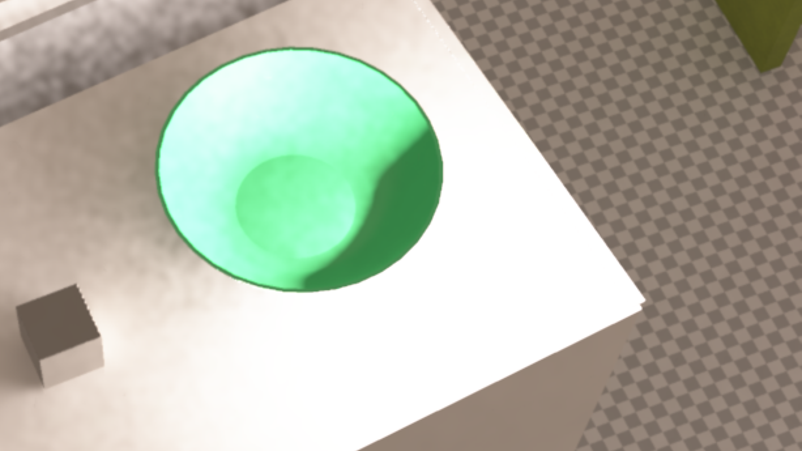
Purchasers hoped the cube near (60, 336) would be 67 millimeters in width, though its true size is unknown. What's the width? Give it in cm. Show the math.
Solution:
Distance from the camera ≈ 106.5 cm
Edge pixels: (27, 349), (94, 323)
Apparent size = √((94 - 27)² + (349 - 323)²) = 72 px
Focal length ≈ 1860 px
Physical size = distance from the camera × apparent size / focal length = 106.5 × 72 / 1860 = 4.1 cm
